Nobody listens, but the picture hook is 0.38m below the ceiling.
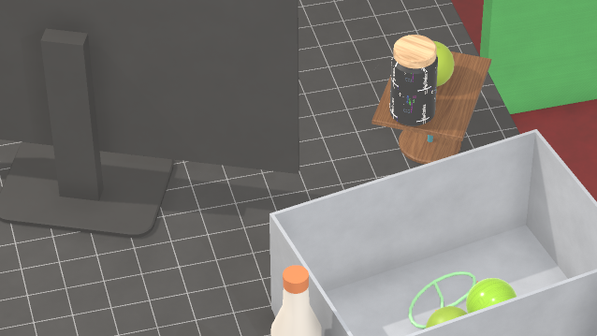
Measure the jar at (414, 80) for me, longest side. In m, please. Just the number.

0.12

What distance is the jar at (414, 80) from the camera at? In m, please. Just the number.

2.64

